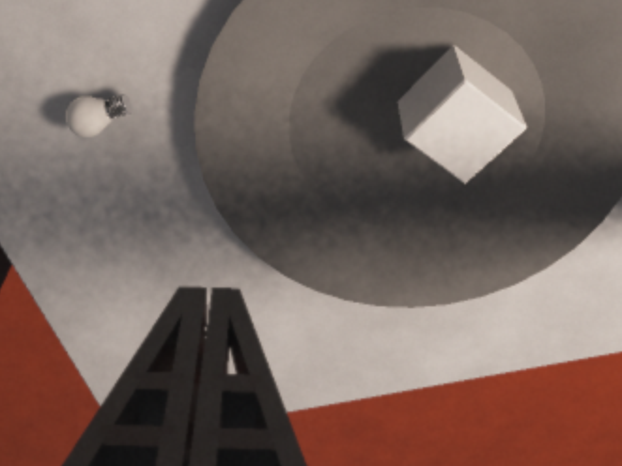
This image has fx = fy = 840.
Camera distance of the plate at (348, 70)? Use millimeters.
459
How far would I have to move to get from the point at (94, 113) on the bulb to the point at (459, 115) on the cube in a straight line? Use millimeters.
196
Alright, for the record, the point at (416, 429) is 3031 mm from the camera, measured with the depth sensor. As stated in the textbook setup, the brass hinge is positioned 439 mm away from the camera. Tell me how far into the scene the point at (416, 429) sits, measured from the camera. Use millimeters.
3031
